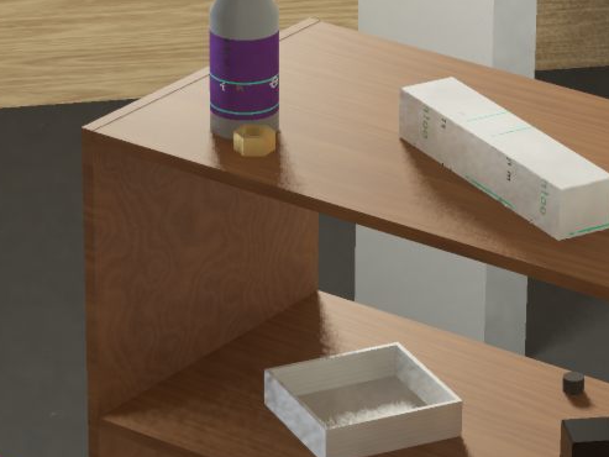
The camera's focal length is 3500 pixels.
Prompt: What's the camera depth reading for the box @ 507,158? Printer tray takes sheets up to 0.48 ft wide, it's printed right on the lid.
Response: 7.8 ft.

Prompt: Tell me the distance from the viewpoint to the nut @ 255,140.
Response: 8 ft.

